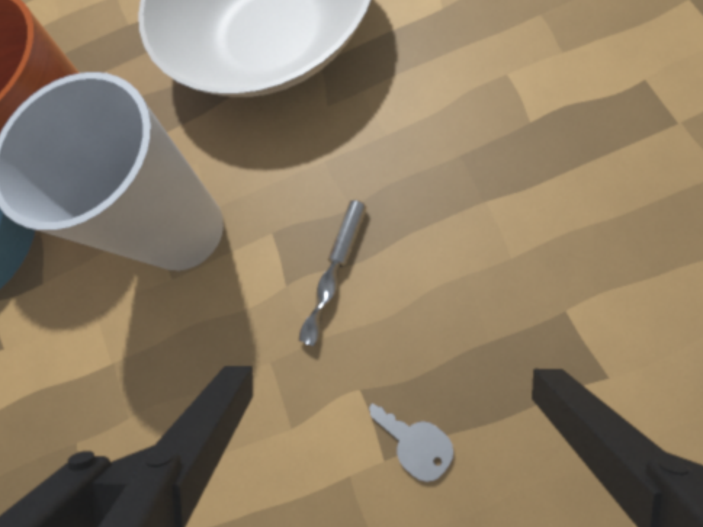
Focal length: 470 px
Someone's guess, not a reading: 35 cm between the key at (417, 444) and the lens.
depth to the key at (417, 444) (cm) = 21.8
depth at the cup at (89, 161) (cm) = 23.4
